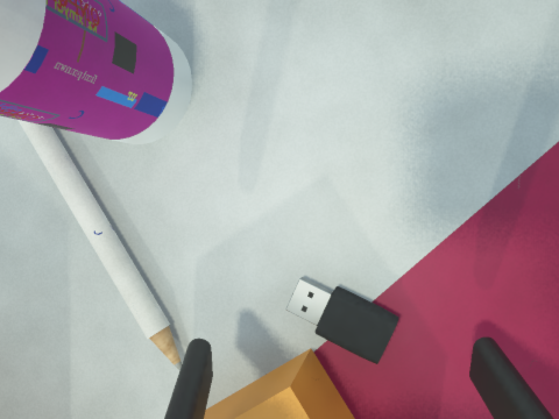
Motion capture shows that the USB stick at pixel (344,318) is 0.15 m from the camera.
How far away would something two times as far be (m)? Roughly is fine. 0.3 m
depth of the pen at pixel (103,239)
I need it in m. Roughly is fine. 0.17 m
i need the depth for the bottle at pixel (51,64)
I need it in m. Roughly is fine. 0.11 m
